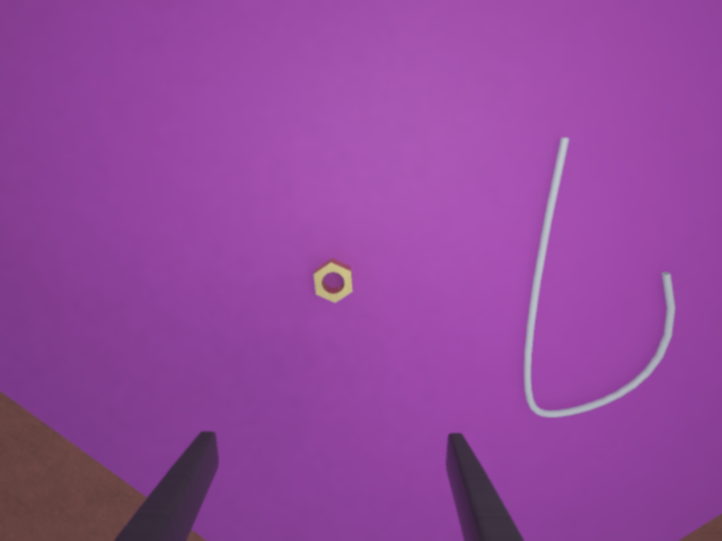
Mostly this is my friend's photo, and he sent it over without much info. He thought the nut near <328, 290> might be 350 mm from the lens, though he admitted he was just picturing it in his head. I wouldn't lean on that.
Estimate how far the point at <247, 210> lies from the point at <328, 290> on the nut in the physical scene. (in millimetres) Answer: 100 millimeters
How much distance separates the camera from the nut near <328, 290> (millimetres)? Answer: 385 millimeters
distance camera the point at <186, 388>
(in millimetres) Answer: 424 millimeters
